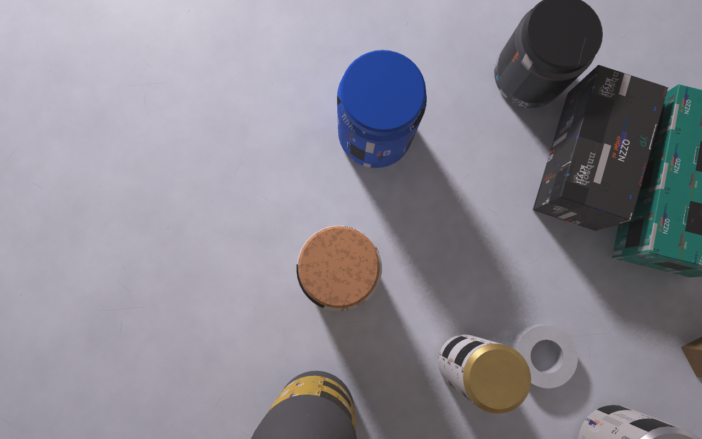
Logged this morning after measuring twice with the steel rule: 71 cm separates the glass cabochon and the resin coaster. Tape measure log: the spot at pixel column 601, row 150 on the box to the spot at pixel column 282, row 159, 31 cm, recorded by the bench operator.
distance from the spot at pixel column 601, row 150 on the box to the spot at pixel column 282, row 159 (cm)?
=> 31 centimetres.
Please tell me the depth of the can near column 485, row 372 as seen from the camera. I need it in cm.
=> ~46.3 centimetres.
